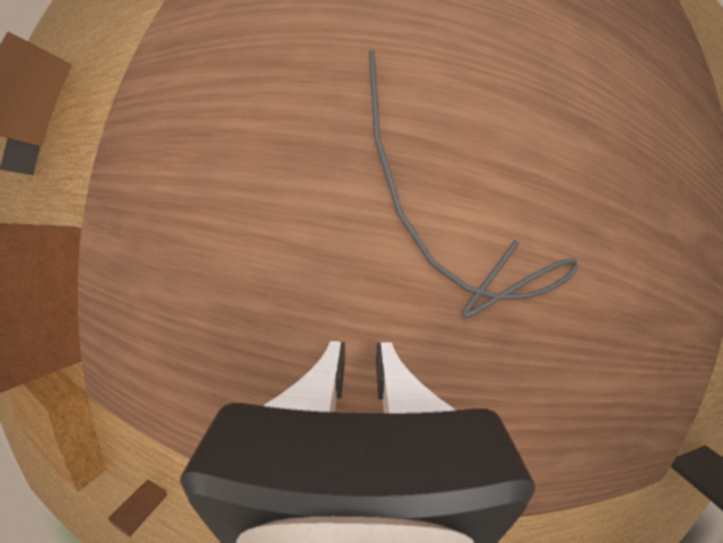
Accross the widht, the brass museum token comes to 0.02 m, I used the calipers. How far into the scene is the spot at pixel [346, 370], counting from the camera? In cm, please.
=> About 16.9 centimeters
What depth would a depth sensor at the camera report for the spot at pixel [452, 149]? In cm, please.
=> About 15.7 centimeters
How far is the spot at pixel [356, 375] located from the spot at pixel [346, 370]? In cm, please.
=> About 0.7 centimeters
